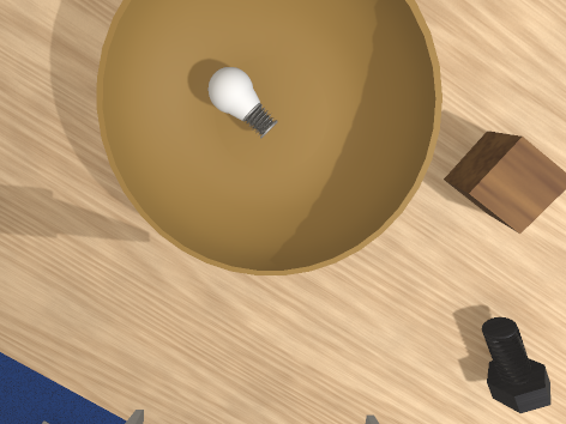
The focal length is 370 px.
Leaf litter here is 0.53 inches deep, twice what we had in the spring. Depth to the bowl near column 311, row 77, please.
About 8.1 inches.
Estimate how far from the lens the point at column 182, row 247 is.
About 7.7 inches.
